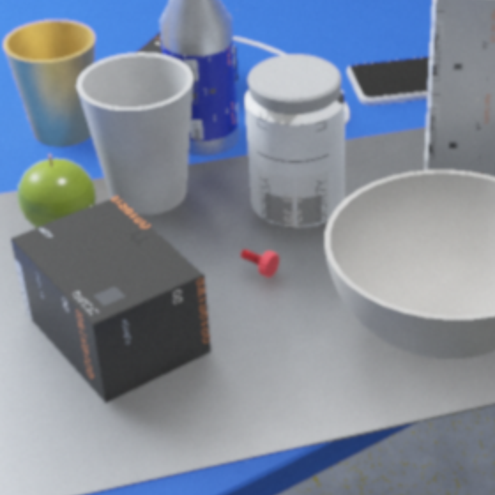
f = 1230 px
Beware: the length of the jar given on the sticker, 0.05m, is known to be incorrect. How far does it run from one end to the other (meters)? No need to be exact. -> 0.13
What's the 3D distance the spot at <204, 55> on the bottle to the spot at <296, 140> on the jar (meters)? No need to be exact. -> 0.14
